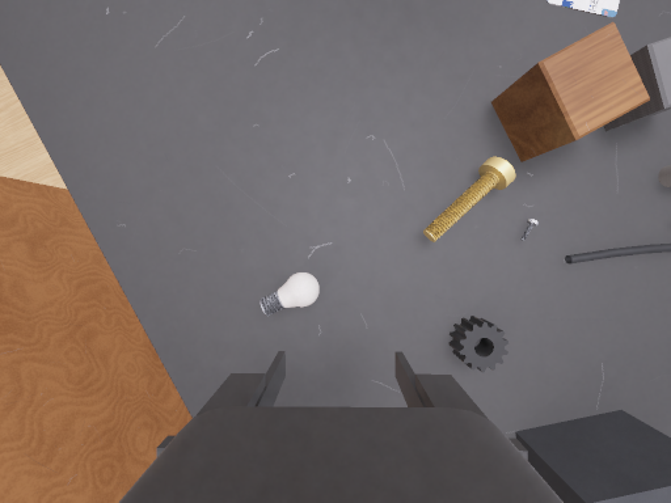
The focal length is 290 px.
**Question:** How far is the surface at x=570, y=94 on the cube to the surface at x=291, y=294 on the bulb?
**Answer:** 20.2 centimeters

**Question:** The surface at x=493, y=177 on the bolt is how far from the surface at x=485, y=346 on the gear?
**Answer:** 12.1 centimeters

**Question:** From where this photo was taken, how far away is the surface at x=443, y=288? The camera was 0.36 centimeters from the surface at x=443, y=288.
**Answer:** It looks closer to 21.6 centimeters, so I'd double-check that 0.36 centimeters.

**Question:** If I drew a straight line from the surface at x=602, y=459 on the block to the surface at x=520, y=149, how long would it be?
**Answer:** 21.3 centimeters

